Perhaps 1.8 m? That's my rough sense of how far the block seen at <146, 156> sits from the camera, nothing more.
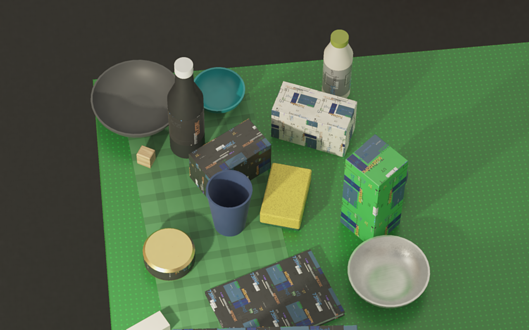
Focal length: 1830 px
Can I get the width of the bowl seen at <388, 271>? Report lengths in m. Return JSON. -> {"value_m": 0.13}
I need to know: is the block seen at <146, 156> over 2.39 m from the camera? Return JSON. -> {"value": true}
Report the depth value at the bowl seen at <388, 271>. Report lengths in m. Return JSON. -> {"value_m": 2.99}
